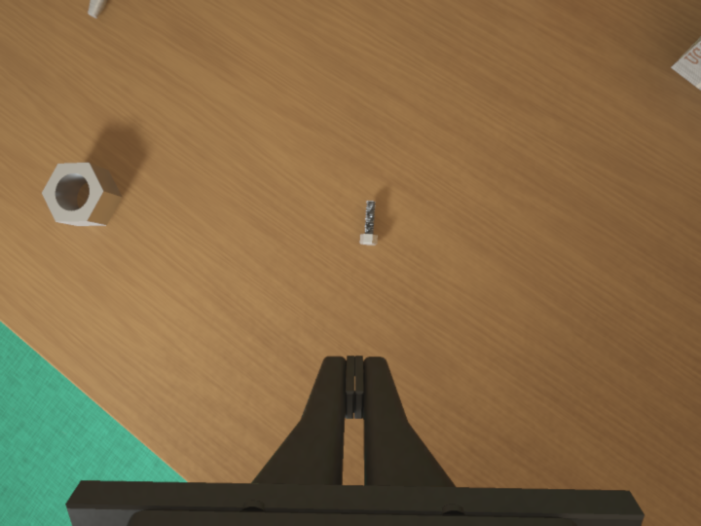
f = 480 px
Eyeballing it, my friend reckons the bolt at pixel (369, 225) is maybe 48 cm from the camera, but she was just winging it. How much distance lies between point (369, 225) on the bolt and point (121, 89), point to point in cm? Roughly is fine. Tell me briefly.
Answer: 17 cm or so.
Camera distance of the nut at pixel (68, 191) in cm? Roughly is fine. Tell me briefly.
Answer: Roughly 27 cm from the viewpoint.
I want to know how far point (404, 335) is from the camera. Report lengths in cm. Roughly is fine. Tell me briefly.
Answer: Looks like 25 cm.
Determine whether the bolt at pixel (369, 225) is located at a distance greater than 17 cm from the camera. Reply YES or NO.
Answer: YES
